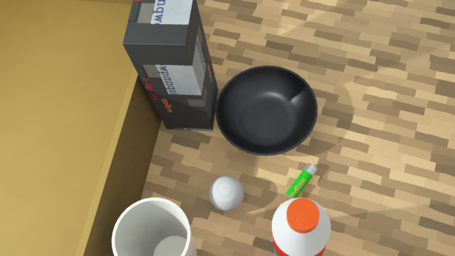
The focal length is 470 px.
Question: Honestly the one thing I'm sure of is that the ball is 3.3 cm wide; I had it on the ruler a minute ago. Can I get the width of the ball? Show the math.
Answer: Real size ≈ 3.3 cm (from the question)
No estimate is needed, so the answer is 3.3 cm.
